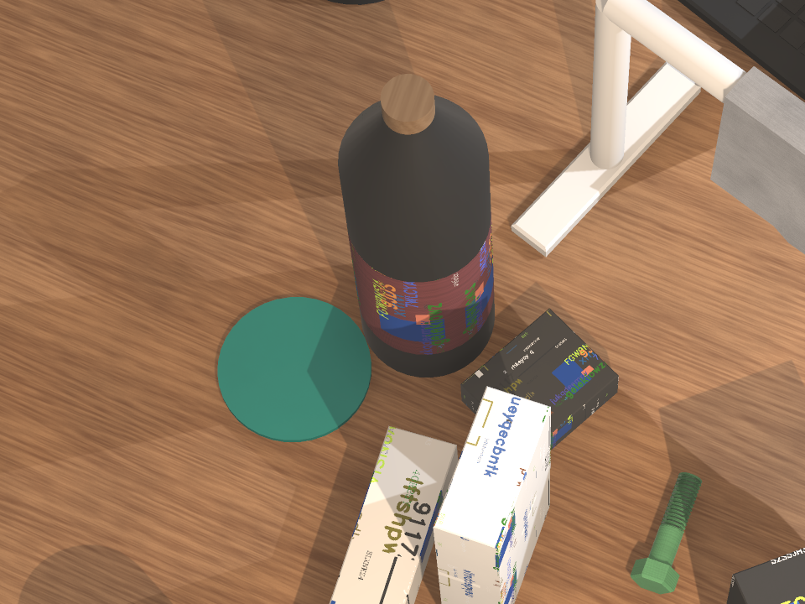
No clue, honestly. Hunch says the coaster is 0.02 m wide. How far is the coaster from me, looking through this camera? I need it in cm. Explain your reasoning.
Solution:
Actual span ≈ 10.0 cm
Opposite edges: (218, 369), (371, 369)
Span in the image = 371 - 218 = 153 px
Focal length ≈ 2780 px
Distance from the camera = focal length × actual span / span in the image = 2780 × 10.0 / 153 = 181.7 cm
